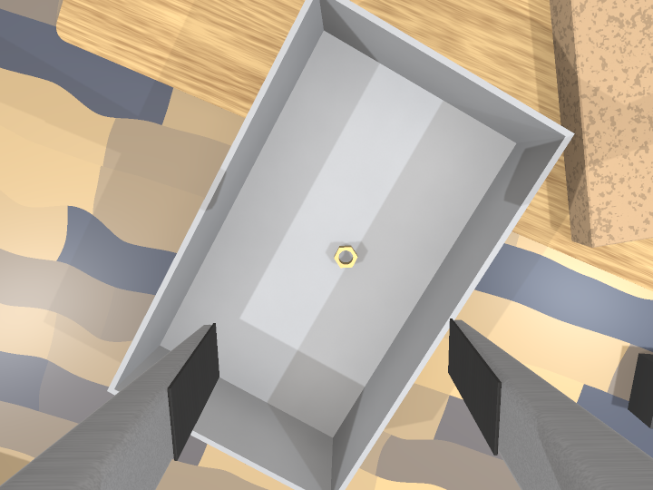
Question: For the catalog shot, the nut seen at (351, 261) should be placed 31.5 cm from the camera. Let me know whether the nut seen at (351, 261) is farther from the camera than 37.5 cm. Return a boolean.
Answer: false

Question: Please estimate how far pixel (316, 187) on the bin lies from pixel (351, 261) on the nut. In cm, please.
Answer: about 5.1 cm

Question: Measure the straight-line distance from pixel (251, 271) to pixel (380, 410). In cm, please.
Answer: about 11.5 cm

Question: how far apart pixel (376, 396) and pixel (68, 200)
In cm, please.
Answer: about 23.1 cm

